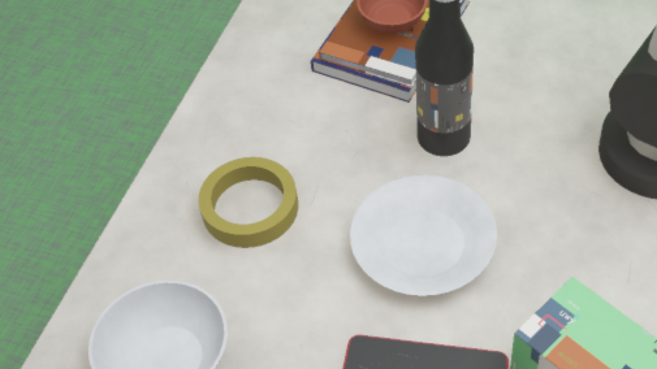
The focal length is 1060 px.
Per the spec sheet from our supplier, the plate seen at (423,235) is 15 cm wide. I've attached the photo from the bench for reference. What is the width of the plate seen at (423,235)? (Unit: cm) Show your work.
Actual size = 15.0 cm (from the question)
No estimate is needed, so the answer is 15.0 cm.
